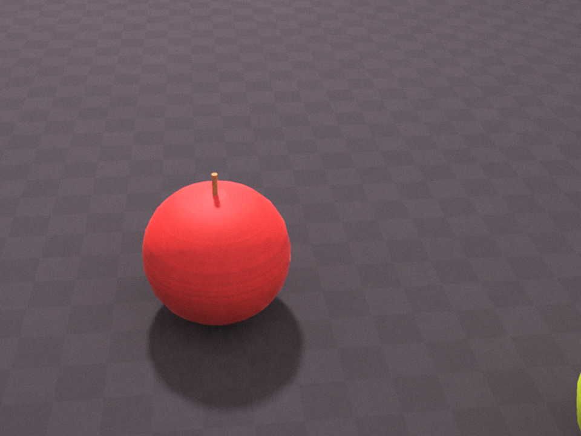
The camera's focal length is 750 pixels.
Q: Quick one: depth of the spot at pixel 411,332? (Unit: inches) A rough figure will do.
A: 14
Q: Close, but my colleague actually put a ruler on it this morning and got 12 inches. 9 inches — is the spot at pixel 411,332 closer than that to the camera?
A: Nope
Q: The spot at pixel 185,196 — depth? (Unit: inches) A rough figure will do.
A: 11
